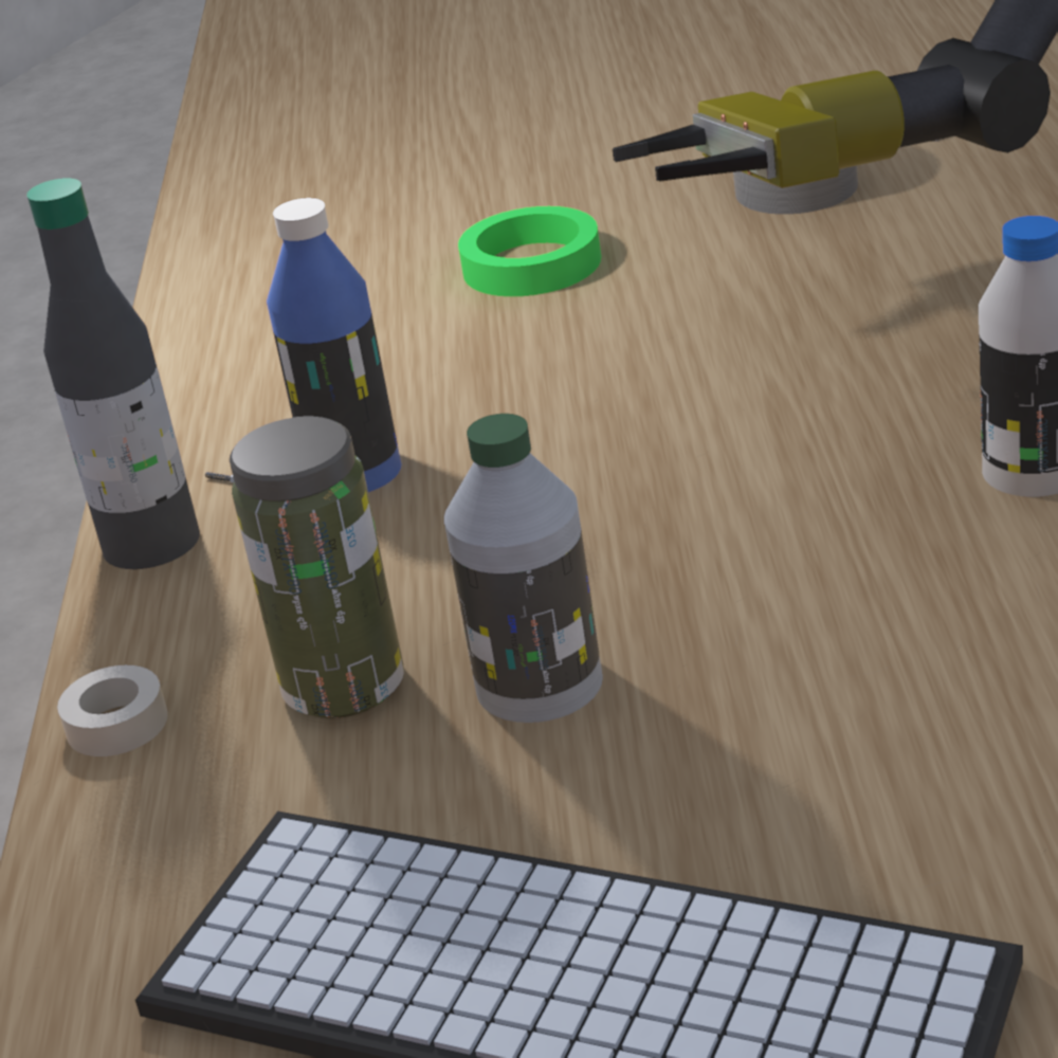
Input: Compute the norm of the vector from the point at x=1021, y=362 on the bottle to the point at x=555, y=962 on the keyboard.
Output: I'd say 0.446 m.
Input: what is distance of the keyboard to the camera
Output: That's 0.883 m.
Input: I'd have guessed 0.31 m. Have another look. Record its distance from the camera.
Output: Approximately 0.883 m.
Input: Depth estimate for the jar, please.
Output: Approximately 1.023 m.
